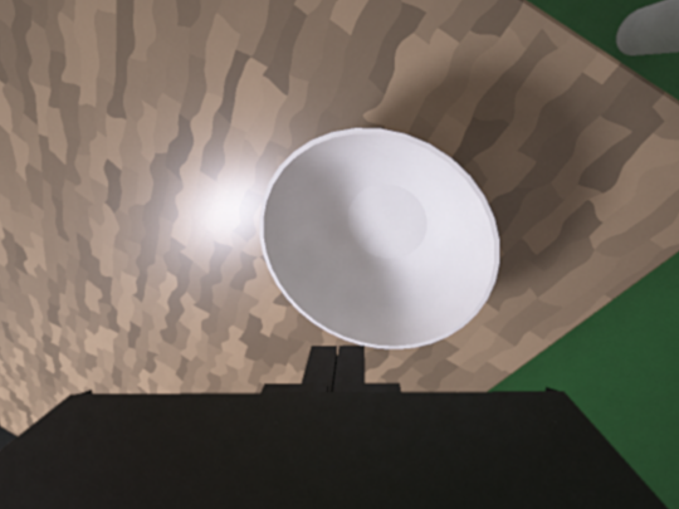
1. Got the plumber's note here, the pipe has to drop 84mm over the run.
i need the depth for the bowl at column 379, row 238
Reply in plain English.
Its depth is about 300mm.
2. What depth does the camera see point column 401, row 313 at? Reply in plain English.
292mm or so.
